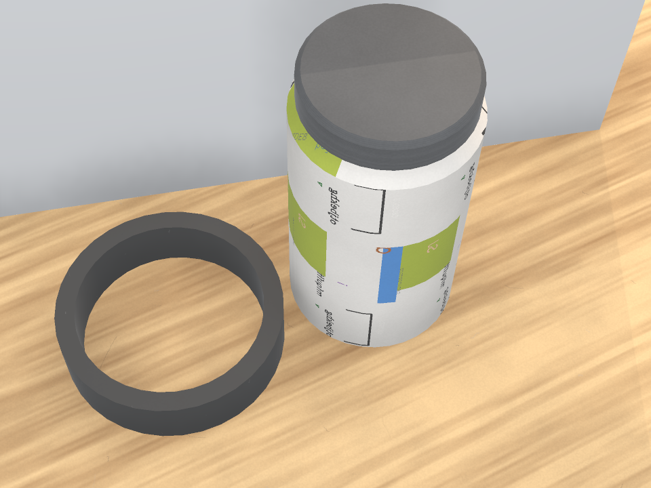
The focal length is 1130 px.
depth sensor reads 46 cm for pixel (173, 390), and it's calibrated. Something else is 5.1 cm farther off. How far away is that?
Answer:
51.1 cm.
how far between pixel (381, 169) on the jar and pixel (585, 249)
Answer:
16.6 cm.
